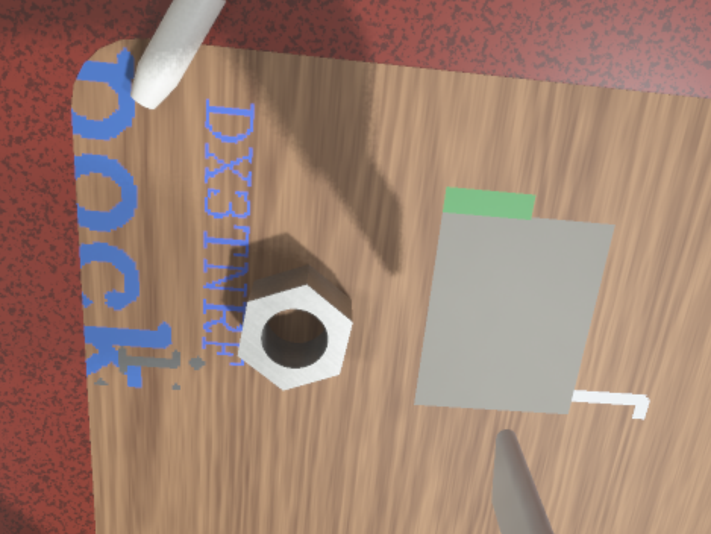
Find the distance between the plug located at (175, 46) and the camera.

0.142 meters

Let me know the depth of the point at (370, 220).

0.167 meters

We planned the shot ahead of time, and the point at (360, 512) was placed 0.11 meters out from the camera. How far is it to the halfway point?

0.055 meters

